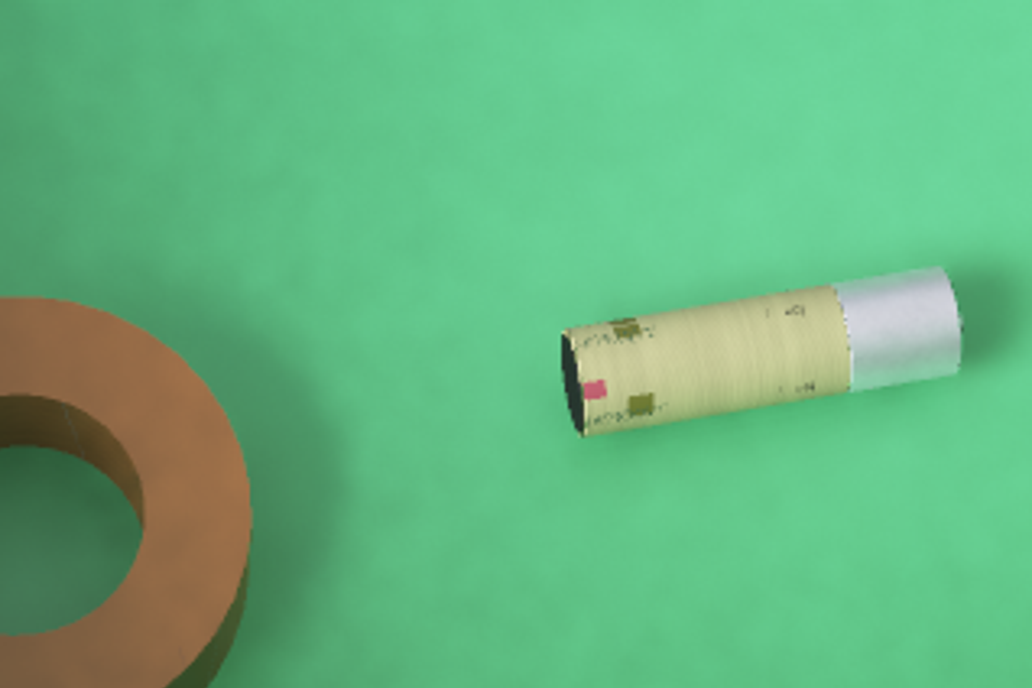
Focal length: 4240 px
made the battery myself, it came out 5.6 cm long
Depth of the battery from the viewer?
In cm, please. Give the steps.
Real span = 5.6 cm (as stated)
Opposite edges: (564, 384), (958, 318)
Span in pixels = sqrt((958 - 564)**2 + (384 - 318)**2) = 399 px
Distance from the camera = focal length * real span / span in pixels = 4240 * 5.6 / 399 = 59.5 cm
